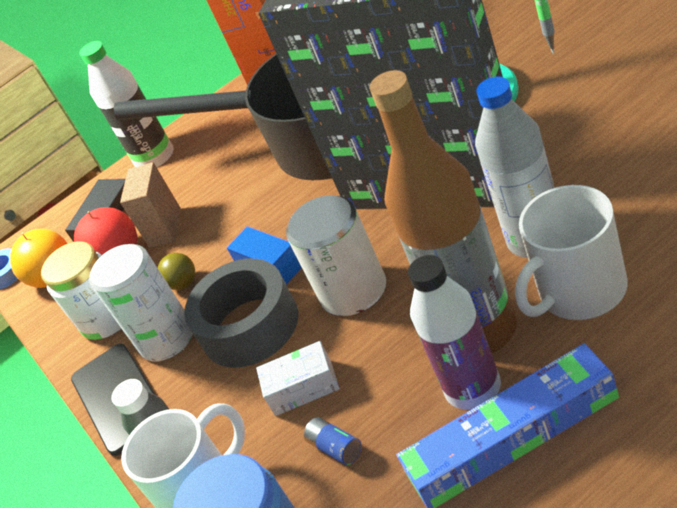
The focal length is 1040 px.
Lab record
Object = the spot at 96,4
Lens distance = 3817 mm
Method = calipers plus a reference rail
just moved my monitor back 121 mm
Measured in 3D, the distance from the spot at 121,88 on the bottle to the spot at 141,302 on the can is 364 mm.
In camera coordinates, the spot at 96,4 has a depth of 3817 mm.
